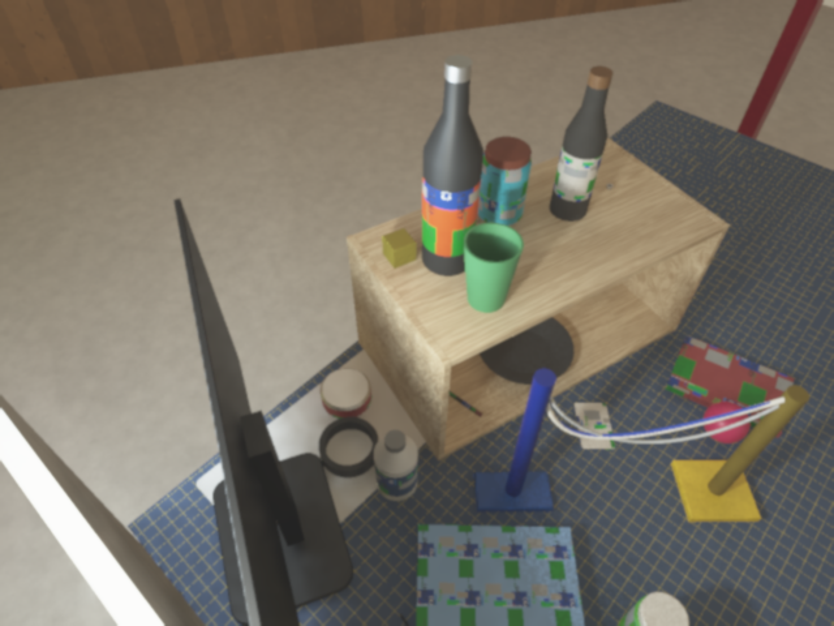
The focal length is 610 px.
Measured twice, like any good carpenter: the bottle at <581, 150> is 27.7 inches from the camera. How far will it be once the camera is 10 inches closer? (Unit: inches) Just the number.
17.7
